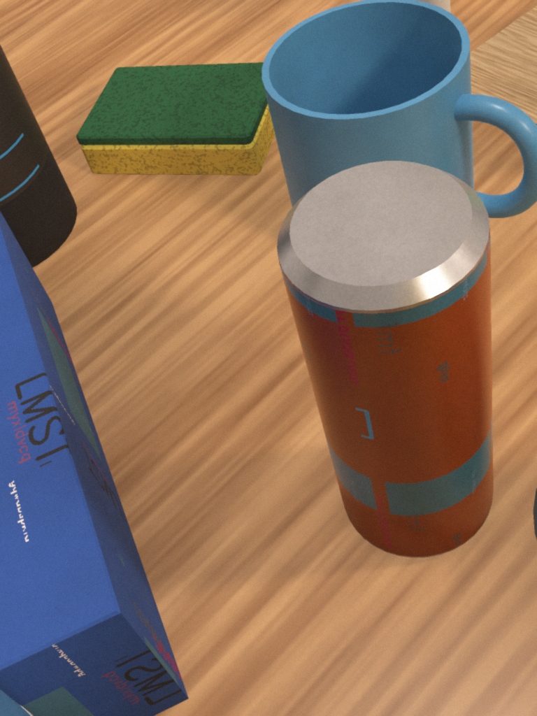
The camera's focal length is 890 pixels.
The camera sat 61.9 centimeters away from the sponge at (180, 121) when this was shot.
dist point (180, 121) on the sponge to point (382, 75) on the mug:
14.9 centimeters.
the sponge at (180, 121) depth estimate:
61.9 centimeters.
